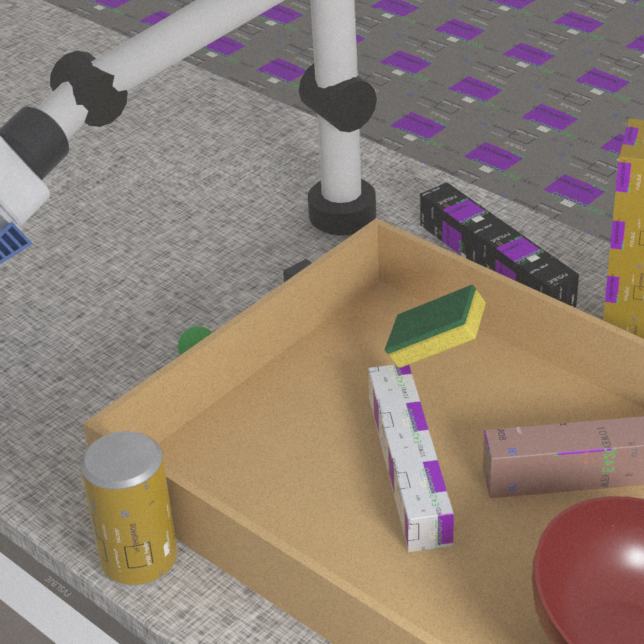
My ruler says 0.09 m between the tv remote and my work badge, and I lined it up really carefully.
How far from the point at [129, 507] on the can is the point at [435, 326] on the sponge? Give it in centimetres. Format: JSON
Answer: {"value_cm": 33.7}
